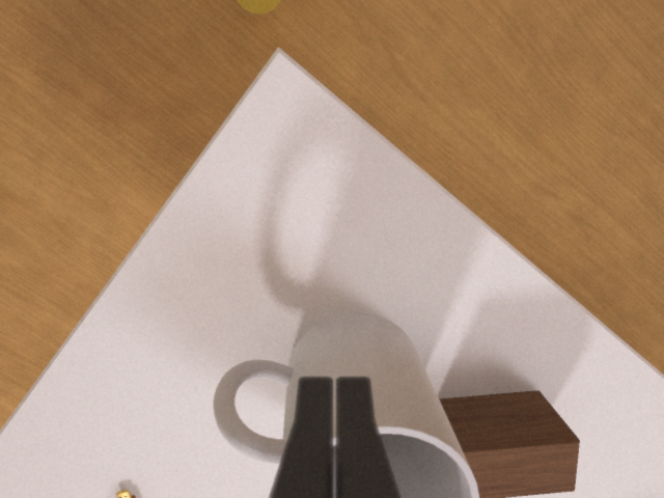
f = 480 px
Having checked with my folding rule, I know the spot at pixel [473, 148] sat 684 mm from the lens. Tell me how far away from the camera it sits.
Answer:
The range from the camera to the spot at pixel [473, 148] is 684 mm.
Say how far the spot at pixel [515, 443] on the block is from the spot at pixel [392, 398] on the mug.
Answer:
From the spot at pixel [515, 443] on the block to the spot at pixel [392, 398] on the mug it is 76 mm.
